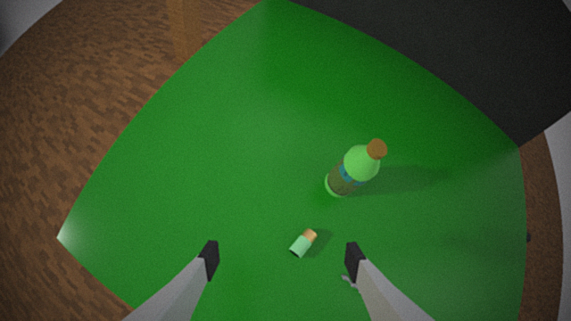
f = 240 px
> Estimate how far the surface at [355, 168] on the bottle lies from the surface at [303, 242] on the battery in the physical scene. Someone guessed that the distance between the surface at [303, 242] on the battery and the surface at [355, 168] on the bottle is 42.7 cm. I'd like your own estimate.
about 15.2 cm
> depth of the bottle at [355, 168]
about 35.6 cm
